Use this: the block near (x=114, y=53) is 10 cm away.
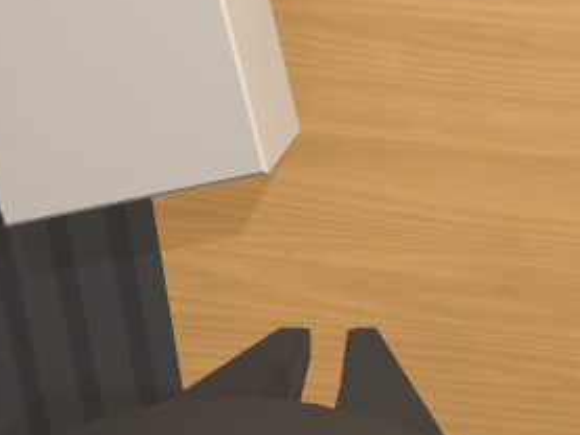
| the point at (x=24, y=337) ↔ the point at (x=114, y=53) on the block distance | 9.2 cm |
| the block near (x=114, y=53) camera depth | 10 cm |
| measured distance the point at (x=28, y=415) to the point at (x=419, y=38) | 13 cm |
